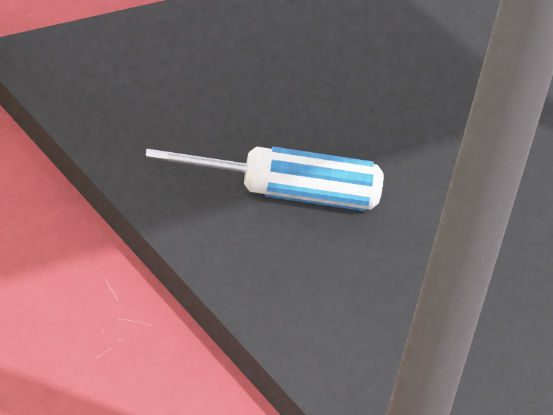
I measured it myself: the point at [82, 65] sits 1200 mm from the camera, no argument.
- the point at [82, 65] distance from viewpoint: 1200 mm
